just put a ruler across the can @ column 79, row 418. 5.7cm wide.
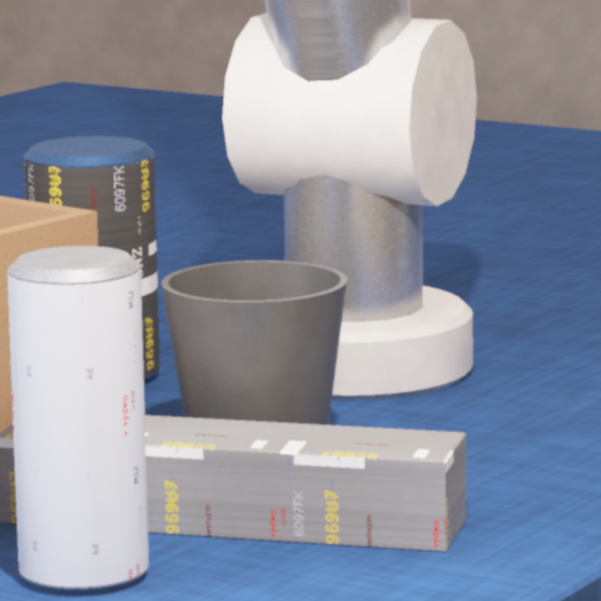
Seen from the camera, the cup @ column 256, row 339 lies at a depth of 139.5cm.
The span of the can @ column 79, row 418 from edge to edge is 5.7cm.
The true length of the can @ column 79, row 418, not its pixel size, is 15.3cm.
